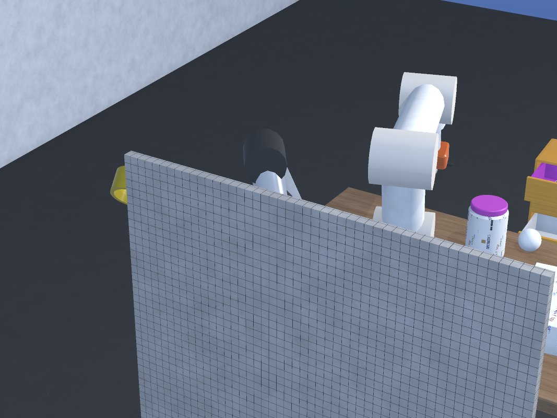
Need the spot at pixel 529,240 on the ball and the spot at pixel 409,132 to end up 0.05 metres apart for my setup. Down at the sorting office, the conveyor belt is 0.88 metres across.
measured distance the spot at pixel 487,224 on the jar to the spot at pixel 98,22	3.24 metres.
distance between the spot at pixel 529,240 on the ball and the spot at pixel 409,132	0.58 metres.
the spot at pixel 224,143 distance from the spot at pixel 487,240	2.77 metres.
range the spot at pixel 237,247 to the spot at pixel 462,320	0.43 metres.
